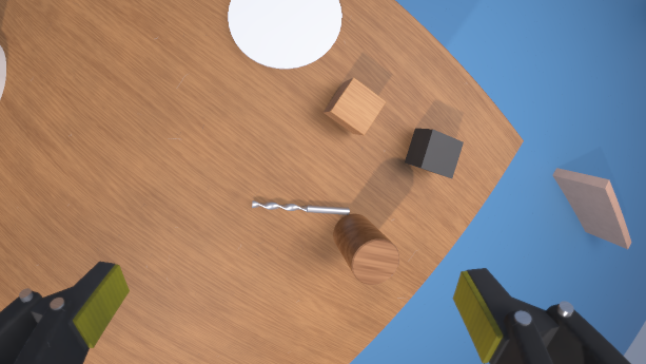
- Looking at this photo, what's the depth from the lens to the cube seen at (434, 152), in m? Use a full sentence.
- In camera coordinates, the cube seen at (434, 152) has a depth of 0.263 m.
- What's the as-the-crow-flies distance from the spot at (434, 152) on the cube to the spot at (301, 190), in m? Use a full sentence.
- Measured point to point, the spot at (434, 152) on the cube and the spot at (301, 190) are 0.122 m apart.
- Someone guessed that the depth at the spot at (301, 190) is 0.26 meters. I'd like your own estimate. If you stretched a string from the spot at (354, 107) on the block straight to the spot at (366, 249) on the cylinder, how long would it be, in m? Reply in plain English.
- Straight-line distance, the spot at (354, 107) on the block to the spot at (366, 249) on the cylinder: 0.11 m.
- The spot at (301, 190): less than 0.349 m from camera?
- yes
